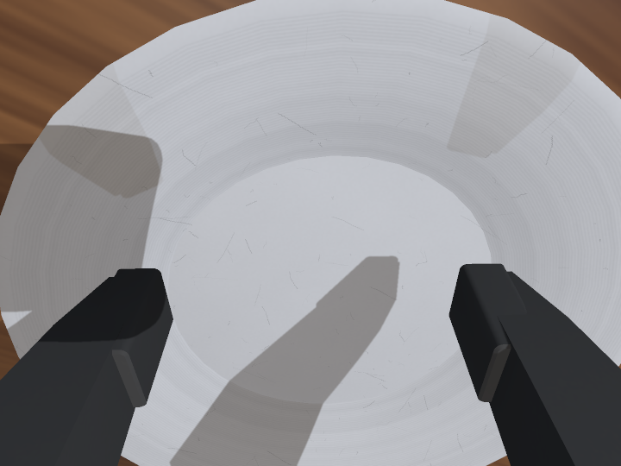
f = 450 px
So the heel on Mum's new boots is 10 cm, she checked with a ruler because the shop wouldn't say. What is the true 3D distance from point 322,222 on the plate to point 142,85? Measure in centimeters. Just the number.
5.4

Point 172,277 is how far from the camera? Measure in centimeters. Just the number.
12.5

